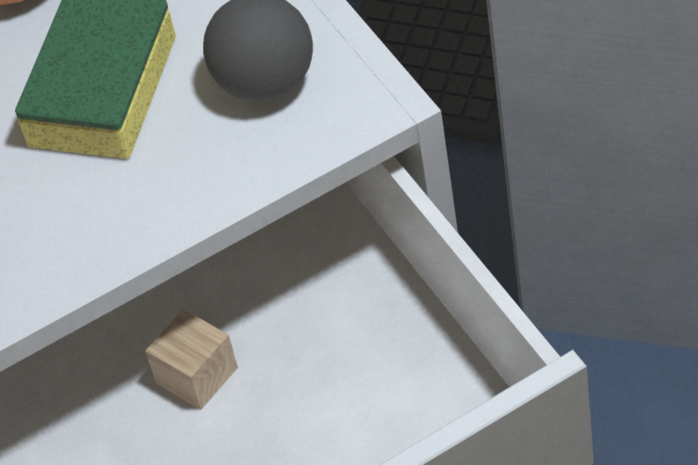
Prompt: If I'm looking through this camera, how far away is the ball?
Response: Approx. 1190 mm.

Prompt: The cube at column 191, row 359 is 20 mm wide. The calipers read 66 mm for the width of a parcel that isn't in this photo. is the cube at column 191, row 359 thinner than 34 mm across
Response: Yes.

